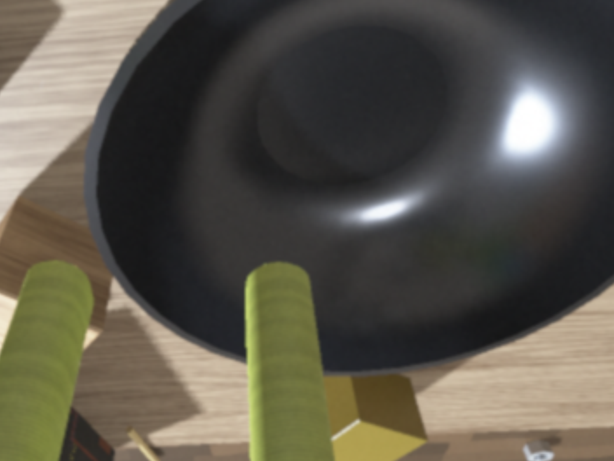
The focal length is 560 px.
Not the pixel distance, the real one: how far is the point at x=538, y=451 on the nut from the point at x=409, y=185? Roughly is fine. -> 23 centimetres.
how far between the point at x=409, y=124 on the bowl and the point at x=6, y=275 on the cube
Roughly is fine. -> 14 centimetres.
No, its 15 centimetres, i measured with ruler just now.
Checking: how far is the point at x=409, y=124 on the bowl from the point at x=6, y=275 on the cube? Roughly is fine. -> 15 centimetres.
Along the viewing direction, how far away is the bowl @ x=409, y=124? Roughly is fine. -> 20 centimetres.
